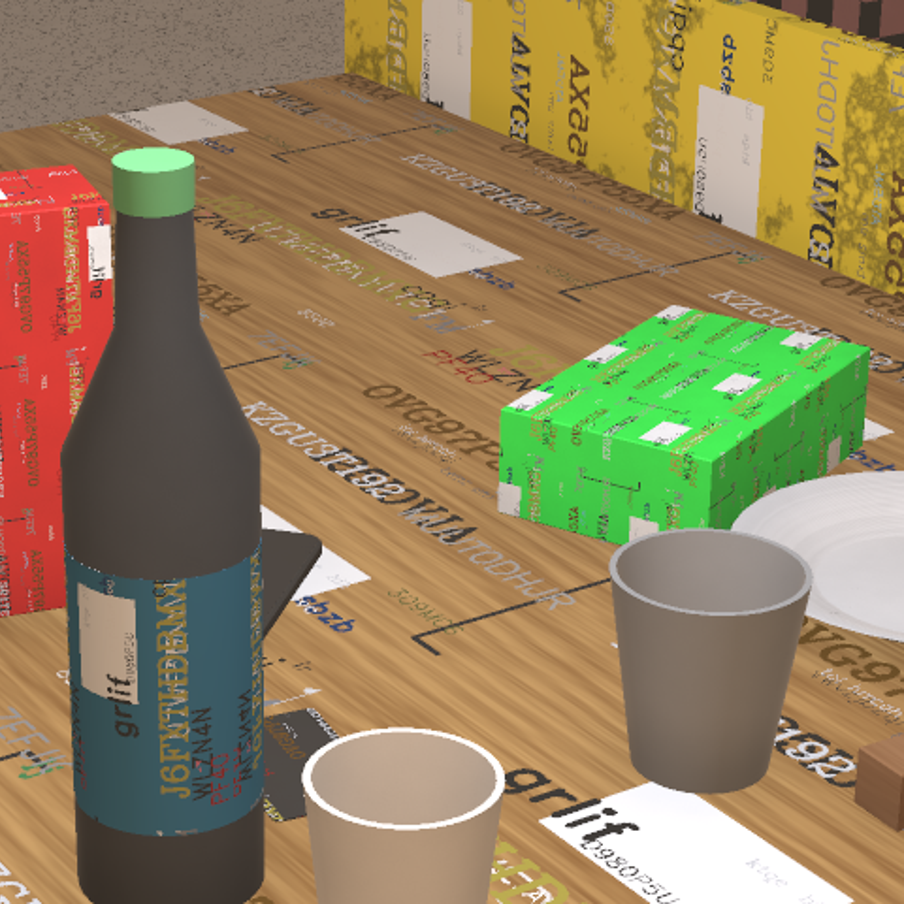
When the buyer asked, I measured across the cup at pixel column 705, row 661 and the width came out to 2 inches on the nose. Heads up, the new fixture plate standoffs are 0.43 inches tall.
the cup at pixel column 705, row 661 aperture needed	2 inches
